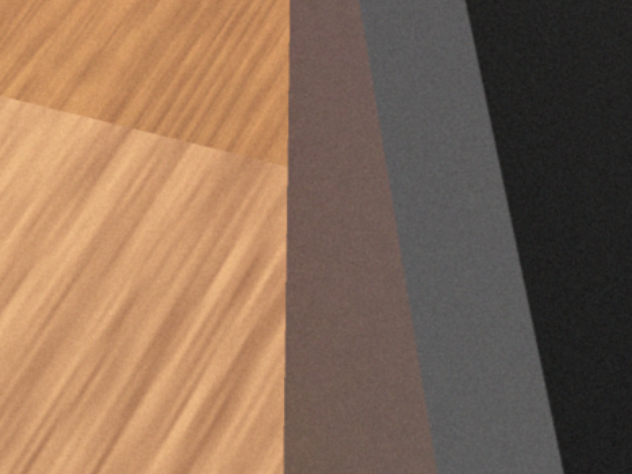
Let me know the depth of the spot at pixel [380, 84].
364 mm
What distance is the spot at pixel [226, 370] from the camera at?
653 mm
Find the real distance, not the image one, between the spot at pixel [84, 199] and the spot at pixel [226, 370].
61 mm
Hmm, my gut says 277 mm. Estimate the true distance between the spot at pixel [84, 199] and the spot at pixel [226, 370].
61 mm
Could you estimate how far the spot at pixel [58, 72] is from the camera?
1806 mm
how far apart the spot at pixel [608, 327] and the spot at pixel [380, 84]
160 mm
